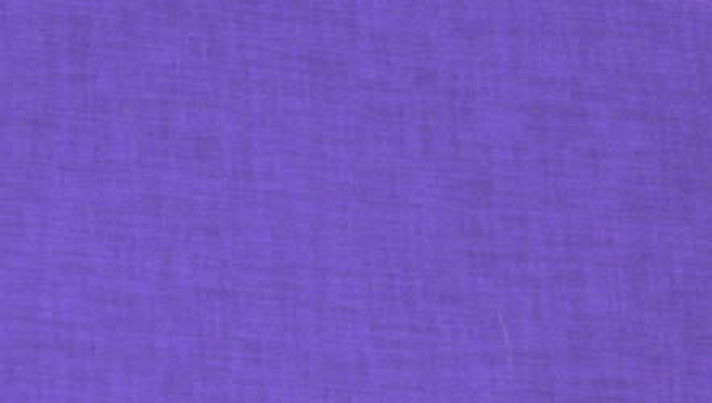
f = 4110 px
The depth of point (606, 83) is 5.1 feet.
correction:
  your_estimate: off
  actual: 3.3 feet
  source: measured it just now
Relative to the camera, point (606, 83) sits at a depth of 3.3 feet.
